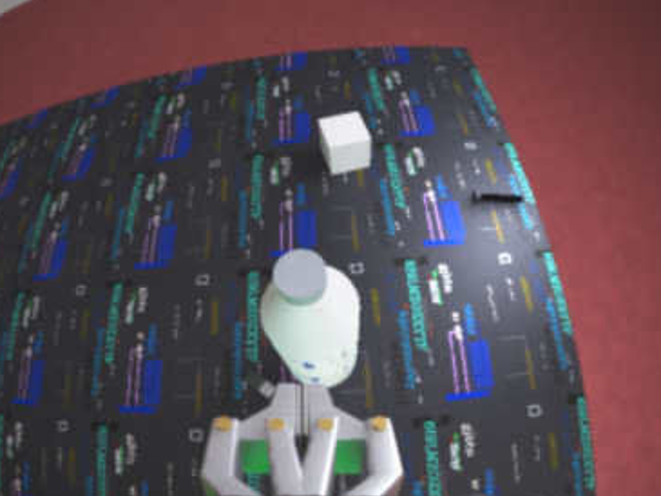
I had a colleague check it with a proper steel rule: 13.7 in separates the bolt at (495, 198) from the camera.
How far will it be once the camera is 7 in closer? That would be 6.7 in.
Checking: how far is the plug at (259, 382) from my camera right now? It's 11 in away.
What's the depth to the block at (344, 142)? The camera is 13.7 in from the block at (344, 142).
